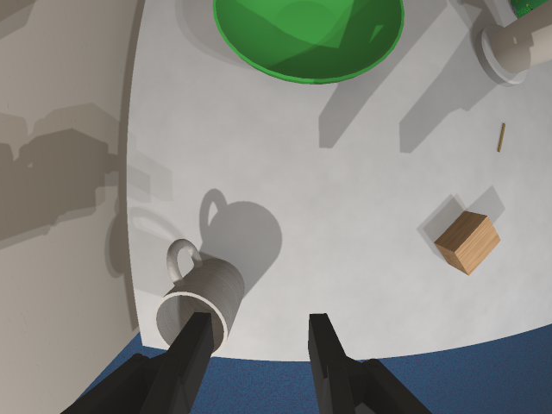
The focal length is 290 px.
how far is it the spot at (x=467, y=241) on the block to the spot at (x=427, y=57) roughly 223 millimetres
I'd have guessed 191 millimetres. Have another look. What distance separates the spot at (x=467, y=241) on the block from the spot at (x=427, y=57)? roughly 223 millimetres
